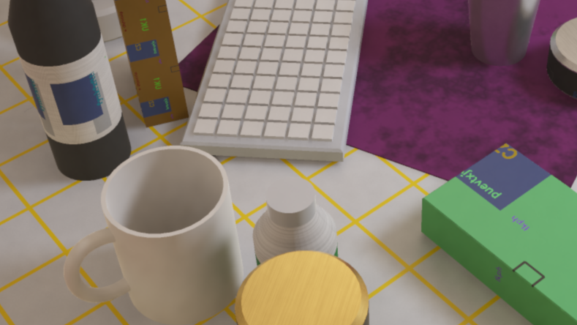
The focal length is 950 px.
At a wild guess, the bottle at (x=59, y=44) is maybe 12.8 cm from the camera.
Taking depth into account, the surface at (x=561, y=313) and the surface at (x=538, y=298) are 1.9 cm apart.
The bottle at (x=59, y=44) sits 66.8 cm from the camera.
